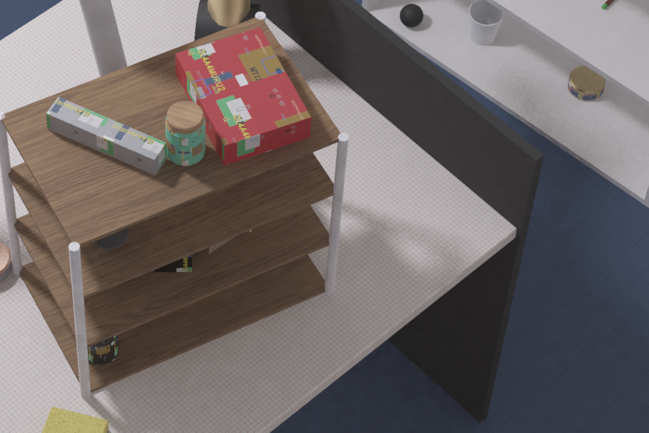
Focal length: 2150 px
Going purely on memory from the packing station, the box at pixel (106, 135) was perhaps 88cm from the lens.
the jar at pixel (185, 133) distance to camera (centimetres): 338
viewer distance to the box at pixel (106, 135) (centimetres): 343
